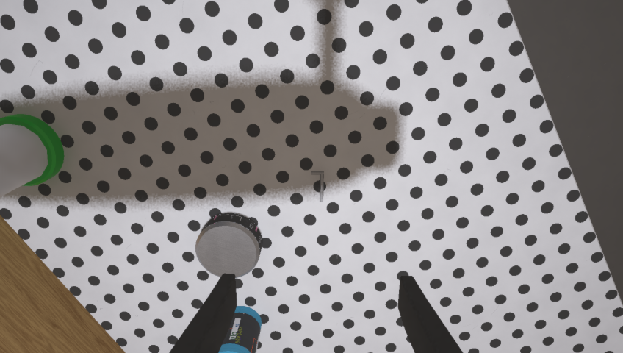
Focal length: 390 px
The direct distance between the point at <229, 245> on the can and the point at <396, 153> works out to 24.6 centimetres.
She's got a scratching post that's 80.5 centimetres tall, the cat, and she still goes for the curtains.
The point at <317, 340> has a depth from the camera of 60.4 centimetres.
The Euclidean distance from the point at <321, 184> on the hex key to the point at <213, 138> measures 15 centimetres.
